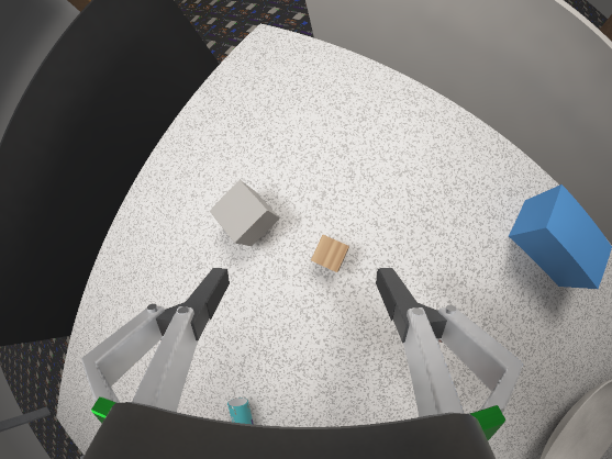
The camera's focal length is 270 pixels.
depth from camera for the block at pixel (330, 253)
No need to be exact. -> approximately 8 inches
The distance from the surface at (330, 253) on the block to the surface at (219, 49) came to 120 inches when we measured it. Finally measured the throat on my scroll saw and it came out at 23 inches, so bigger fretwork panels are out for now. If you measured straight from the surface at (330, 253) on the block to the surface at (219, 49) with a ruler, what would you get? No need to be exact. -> 120 inches
